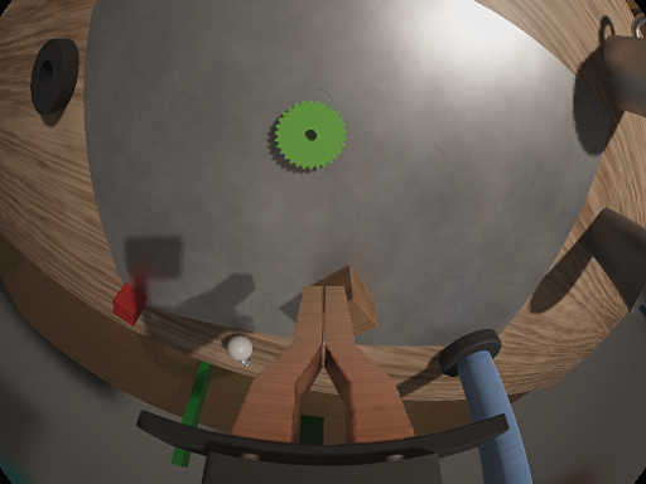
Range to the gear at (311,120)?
5 inches
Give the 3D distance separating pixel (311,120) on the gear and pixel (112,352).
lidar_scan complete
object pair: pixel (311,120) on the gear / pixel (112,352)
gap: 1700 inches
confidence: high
Roughly 116 inches. The 1700 inches figure must have the wrong number or unit.
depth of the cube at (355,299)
6 inches
